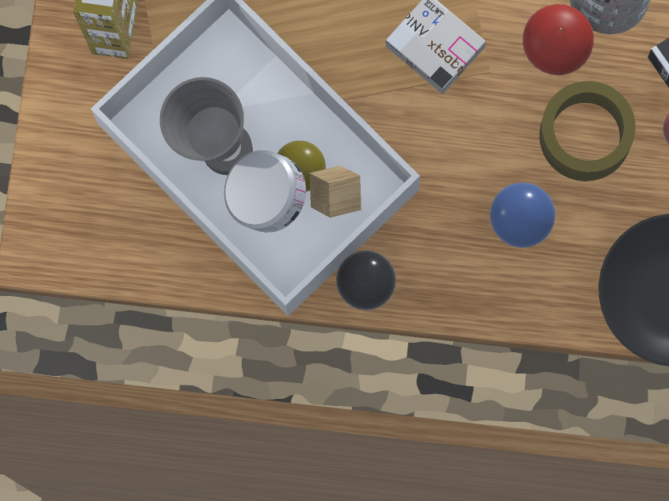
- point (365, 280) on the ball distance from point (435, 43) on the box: 0.28 meters
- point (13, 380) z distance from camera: 2.16 meters
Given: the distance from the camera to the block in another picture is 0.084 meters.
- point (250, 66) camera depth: 2.81 meters
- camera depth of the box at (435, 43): 2.78 meters
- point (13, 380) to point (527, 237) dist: 0.75 meters
